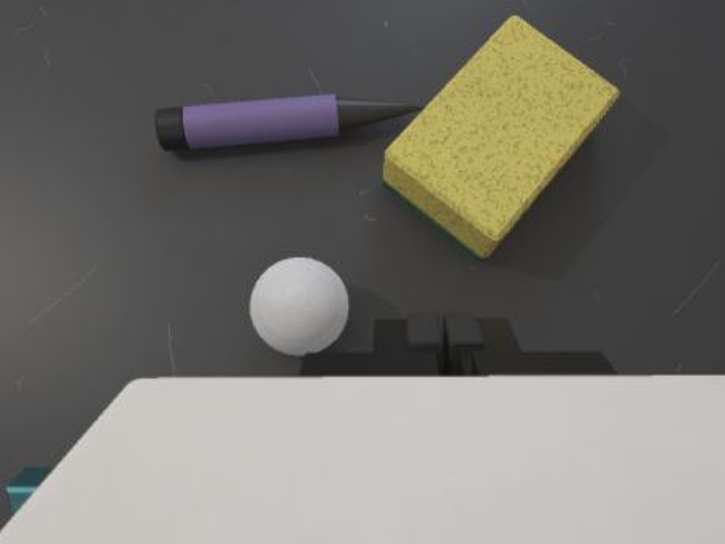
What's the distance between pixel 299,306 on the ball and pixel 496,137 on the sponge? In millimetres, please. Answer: 111
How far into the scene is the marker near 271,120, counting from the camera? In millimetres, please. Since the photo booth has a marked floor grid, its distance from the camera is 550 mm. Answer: 550
